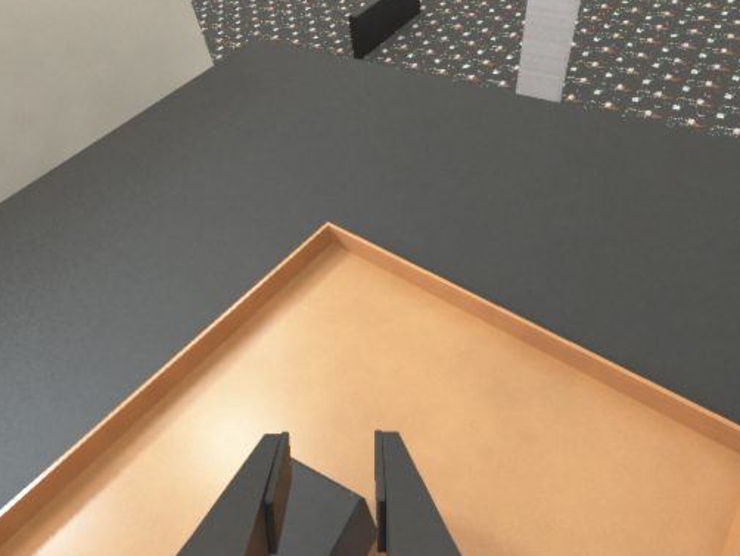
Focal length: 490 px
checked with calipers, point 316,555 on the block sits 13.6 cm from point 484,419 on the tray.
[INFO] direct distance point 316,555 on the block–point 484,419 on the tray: 13.6 cm
